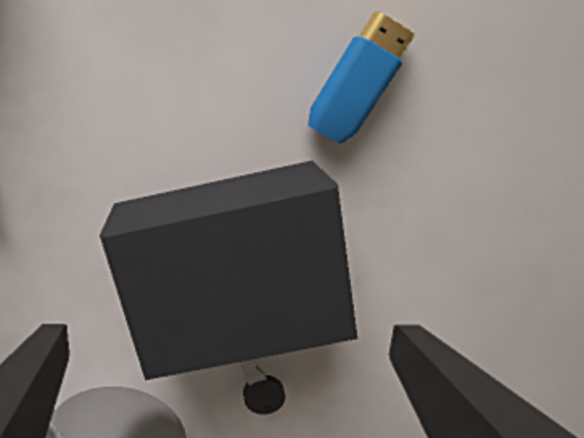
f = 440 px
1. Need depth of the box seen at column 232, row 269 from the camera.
The box seen at column 232, row 269 sits about 14.7 centimetres away.
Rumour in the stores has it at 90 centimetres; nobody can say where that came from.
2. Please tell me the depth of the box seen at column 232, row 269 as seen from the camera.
Roughly 14.7 centimetres from the viewpoint.
